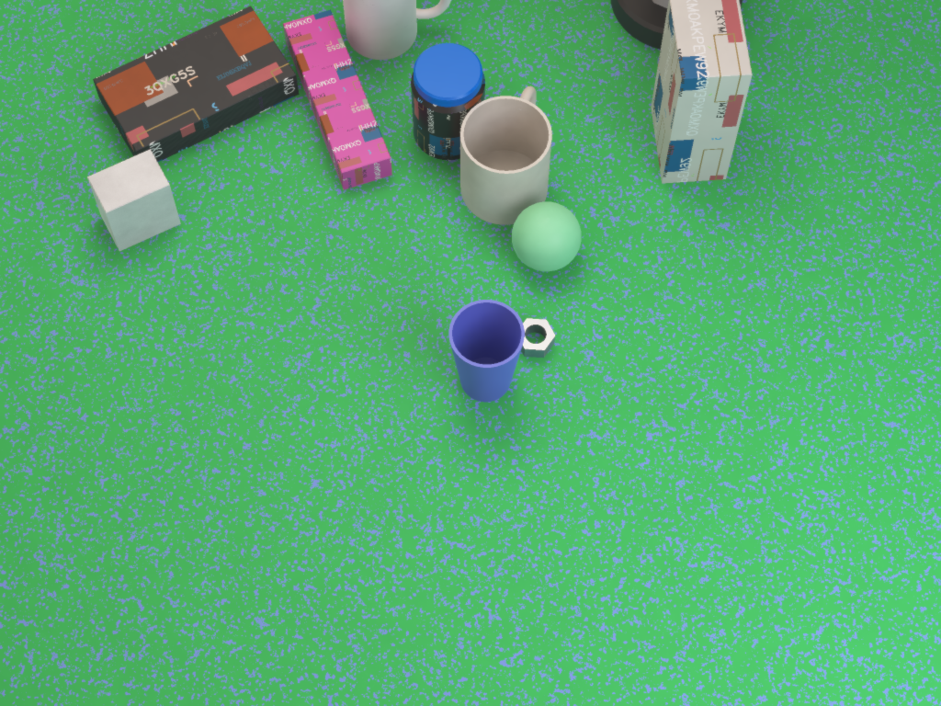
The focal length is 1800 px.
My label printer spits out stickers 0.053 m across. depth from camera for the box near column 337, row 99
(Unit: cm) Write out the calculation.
Physical span: about 5.4 cm
Edge pixels: (312, 109), (362, 89)
Span in the image = sqrt((362 - 312)^2 + (109 - 89)^2) = 54 px
Distance = focal length * physical span / span in the image = 1800 * 5.4 / 54 = 180.0 cm
